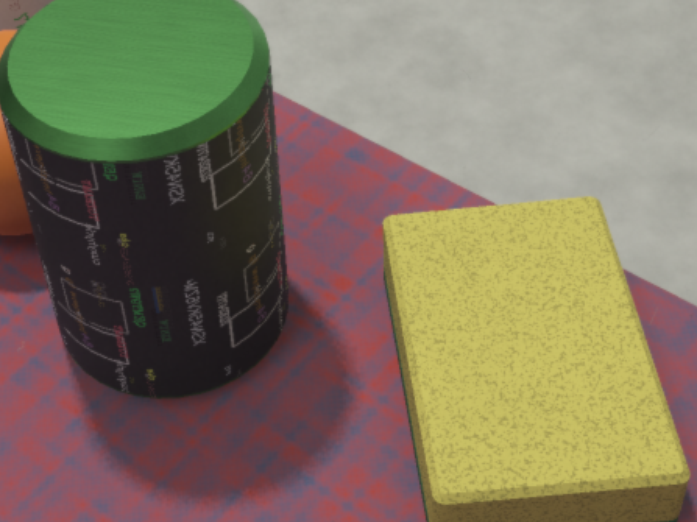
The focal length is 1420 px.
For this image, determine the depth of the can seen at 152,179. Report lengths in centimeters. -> about 35.8 centimetres
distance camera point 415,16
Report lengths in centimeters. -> about 153.7 centimetres
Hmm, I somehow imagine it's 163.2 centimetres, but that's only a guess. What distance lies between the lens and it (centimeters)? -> about 153.7 centimetres
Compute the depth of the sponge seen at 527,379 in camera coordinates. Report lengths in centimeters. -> about 40.2 centimetres
